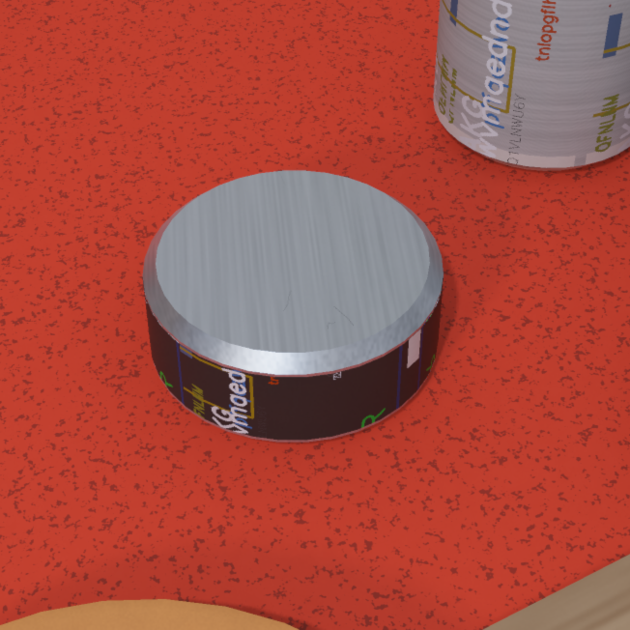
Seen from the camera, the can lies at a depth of 38.1 centimeters.
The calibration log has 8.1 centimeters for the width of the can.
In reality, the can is 8.1 centimeters wide.
